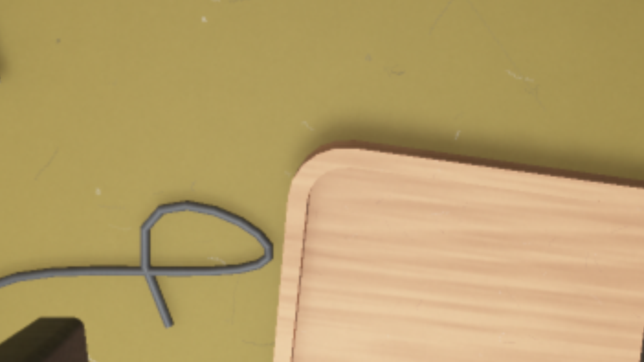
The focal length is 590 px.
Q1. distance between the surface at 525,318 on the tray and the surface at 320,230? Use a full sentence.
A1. The Euclidean distance from the surface at 525,318 on the tray to the surface at 320,230 measures 10.1 cm.

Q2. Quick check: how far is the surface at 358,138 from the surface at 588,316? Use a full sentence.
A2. The vector from the surface at 358,138 to the surface at 588,316 has a length of 13.1 cm.

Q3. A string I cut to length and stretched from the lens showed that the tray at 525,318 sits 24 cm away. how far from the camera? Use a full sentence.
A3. The camera is separated from the tray at 525,318 by 24 cm.

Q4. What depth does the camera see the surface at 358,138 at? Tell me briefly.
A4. The surface at 358,138 sits 22.6 cm from the camera.

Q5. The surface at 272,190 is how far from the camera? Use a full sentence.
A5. Measured from the camera, the surface at 272,190 is 23.7 cm away.

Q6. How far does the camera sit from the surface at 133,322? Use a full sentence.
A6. Measured from the camera, the surface at 133,322 is 26.3 cm away.

